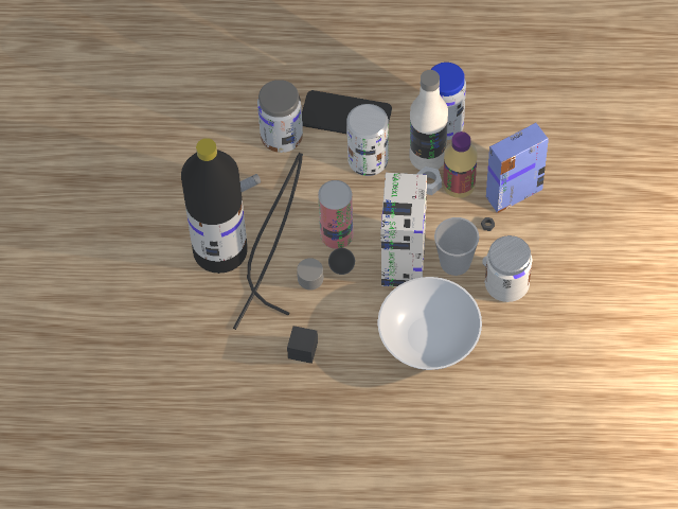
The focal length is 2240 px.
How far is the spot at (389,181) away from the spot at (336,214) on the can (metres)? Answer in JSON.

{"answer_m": 0.1}

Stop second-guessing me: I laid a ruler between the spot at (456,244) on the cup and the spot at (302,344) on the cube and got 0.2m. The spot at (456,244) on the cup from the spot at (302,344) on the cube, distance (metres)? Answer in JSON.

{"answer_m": 0.2}

